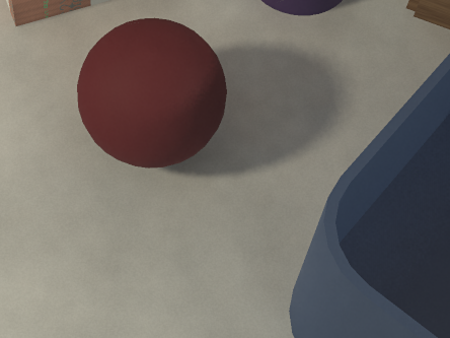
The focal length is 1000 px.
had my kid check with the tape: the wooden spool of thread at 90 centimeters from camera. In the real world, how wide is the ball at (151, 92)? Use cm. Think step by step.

Distance from the camera ≈ 43.2 cm
Endpoints: (77, 93), (226, 93)
Size in the image = 226 - 77 = 149 px
True size = distance from the camera × size in the image / focal length = 43.2 × 149 / 1000 = 6.4 cm
